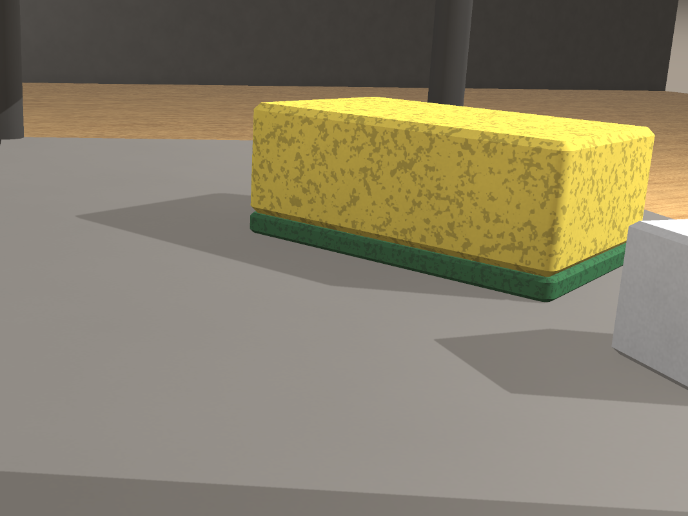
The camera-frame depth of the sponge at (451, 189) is 22.3 centimeters.
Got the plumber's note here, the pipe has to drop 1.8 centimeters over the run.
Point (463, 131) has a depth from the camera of 22 centimeters.
